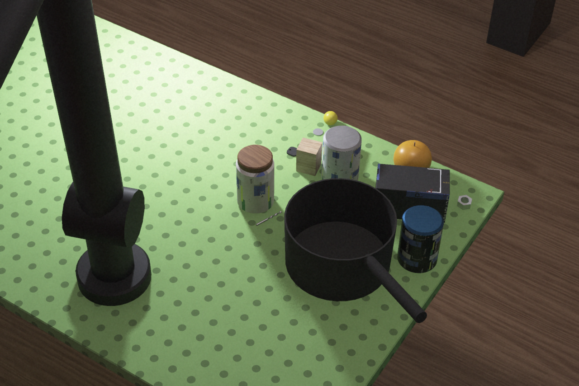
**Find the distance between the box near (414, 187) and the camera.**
1.95 meters

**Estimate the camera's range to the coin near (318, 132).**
2.17 meters

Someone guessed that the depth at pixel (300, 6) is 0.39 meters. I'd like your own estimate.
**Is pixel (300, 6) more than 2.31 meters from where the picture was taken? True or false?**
true

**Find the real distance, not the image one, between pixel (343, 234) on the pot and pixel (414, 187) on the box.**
0.16 meters

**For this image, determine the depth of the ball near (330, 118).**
2.17 meters

